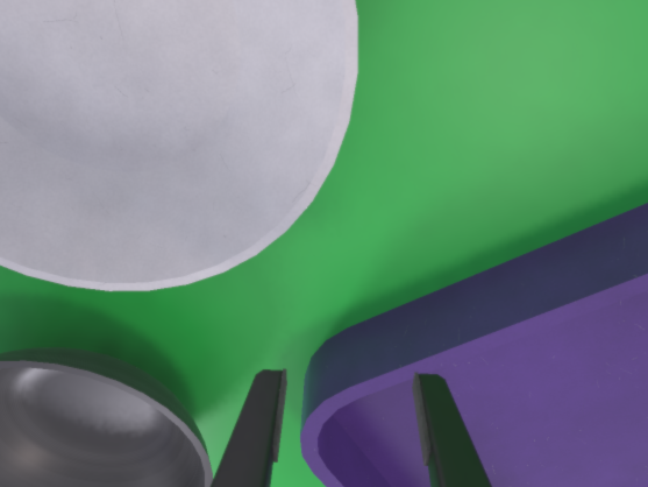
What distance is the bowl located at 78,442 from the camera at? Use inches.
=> 9
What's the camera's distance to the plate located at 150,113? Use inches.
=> 5.9
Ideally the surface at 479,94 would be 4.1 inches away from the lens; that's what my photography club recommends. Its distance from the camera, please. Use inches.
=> 5.8
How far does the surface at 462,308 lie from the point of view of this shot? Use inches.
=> 6.7
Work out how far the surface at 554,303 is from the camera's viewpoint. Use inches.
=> 6
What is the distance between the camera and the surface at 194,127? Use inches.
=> 5.9
